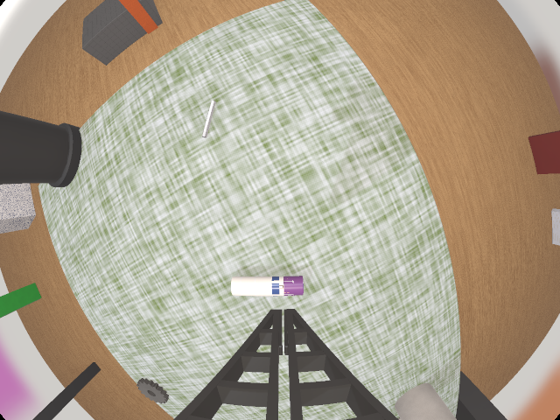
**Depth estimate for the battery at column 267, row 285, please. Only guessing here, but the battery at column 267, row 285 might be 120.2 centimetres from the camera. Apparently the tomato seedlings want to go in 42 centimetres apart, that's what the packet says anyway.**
18.1 centimetres

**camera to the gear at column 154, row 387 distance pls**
20.4 centimetres

